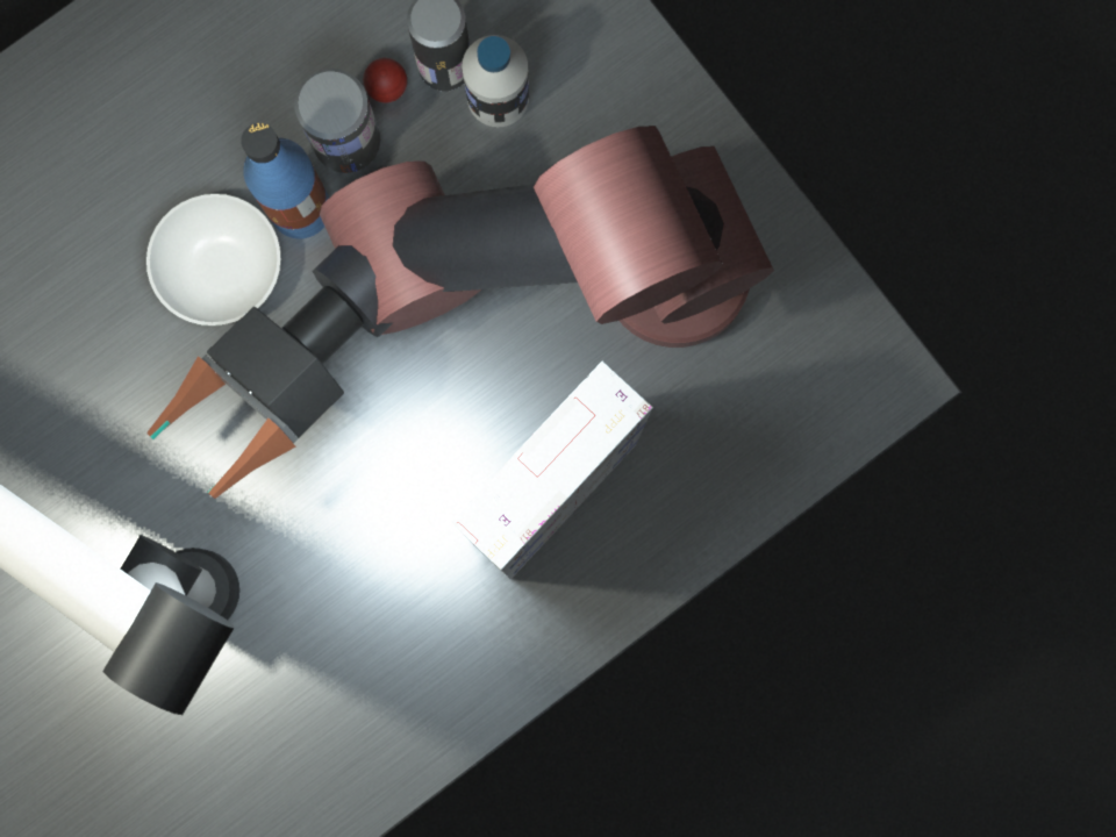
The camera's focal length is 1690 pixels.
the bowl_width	0.4 ft.
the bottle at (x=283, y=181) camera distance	4.8 ft.
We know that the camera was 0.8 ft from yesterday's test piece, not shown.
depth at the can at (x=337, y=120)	5 ft.
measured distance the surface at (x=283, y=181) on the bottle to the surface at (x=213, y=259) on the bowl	0.6 ft.
